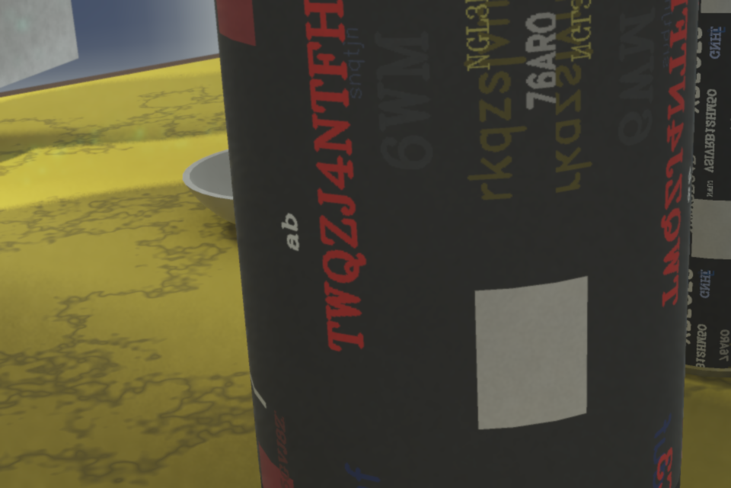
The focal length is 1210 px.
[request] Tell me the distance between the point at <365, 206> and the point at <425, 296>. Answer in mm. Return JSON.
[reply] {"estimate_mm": 18}
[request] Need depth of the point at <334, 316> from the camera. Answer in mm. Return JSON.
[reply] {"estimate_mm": 207}
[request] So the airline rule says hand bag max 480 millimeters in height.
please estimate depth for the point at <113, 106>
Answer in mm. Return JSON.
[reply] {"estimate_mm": 771}
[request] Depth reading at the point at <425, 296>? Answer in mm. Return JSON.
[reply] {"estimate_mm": 199}
